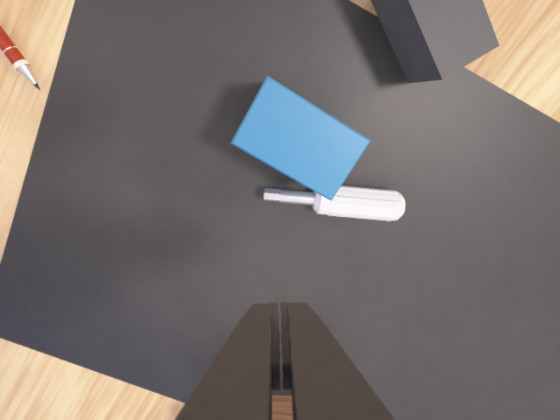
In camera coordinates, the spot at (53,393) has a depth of 26.4 cm.
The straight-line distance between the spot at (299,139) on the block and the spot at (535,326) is 23.1 cm.
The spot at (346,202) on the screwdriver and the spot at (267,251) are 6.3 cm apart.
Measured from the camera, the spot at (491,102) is 20.5 cm away.
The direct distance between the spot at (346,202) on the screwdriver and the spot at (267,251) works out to 6.3 cm.
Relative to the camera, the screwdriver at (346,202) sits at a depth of 20.2 cm.
